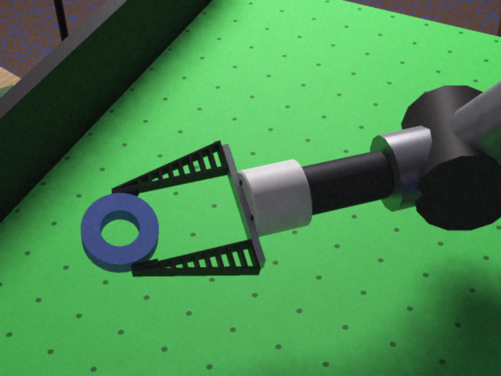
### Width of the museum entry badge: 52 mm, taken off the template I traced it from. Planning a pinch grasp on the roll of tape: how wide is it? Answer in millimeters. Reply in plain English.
Roughly 62 mm.

